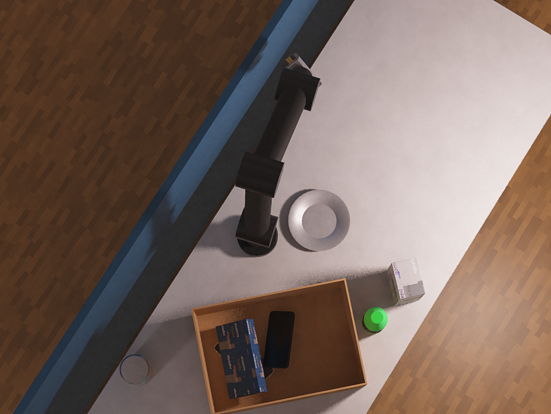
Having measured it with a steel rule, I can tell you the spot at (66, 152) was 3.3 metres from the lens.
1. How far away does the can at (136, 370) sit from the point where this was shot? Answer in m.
2.67 metres.
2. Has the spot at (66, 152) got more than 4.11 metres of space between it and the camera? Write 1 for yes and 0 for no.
0
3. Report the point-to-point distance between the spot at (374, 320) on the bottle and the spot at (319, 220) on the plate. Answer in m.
0.24 metres.
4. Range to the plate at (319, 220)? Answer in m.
2.79 metres.
